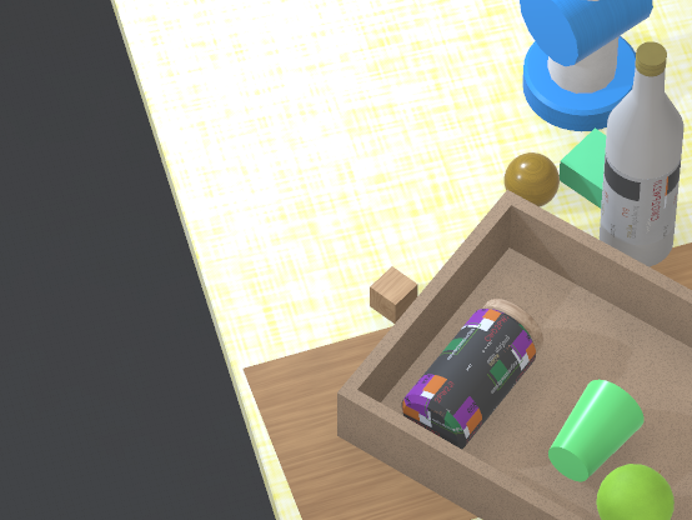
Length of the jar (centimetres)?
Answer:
15 centimetres
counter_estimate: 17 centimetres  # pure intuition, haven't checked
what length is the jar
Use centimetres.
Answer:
15 centimetres
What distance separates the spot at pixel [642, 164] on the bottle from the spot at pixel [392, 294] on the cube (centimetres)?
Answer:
29 centimetres
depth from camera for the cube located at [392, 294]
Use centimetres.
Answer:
458 centimetres
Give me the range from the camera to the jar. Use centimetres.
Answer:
447 centimetres
